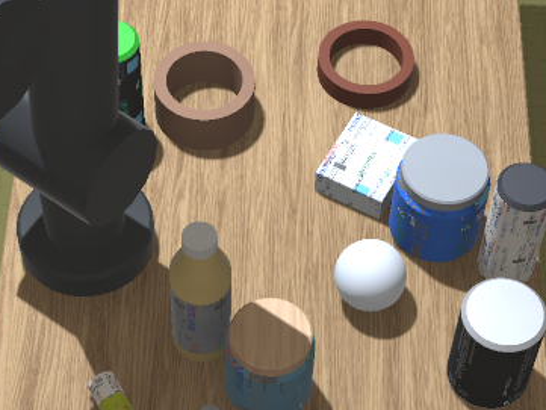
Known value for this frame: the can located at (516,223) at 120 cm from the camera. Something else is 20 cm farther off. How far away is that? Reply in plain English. It works out to 140 cm.
